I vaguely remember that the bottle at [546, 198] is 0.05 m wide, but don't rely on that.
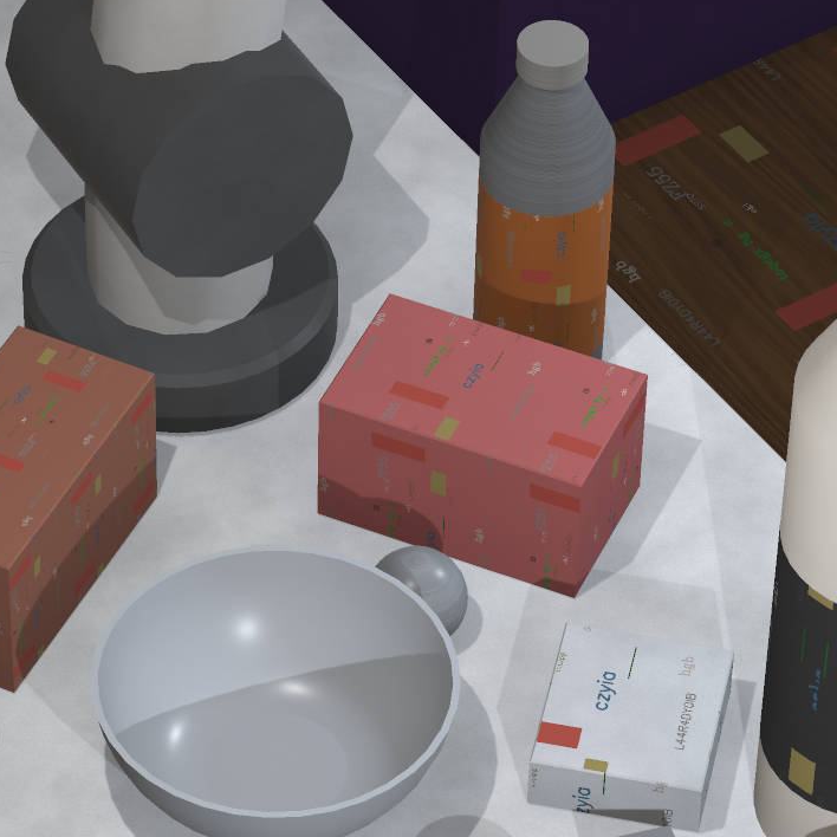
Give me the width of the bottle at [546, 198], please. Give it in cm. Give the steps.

Distance from the camera ≈ 223.5 cm
Endpoints: (479, 184), (611, 191)
Apparent span = √((611 - 479)² + (191 - 184)²) = 132 px
Focal length ≈ 5270 px
Physical span = distance from the camera × apparent span / focal length = 223.5 × 132 / 5270 = 5.6 cm
